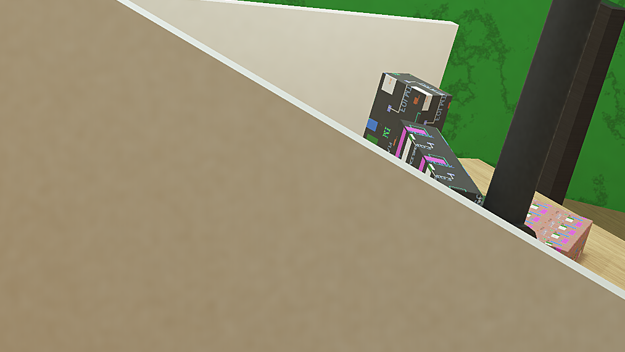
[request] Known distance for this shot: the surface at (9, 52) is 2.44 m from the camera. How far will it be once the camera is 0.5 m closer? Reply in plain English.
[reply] That comes to 1.94 m.
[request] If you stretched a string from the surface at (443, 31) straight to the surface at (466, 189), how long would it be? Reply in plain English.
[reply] Straight line: 1.05 m.
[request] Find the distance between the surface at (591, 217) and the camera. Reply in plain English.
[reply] The depth is 6.04 m.
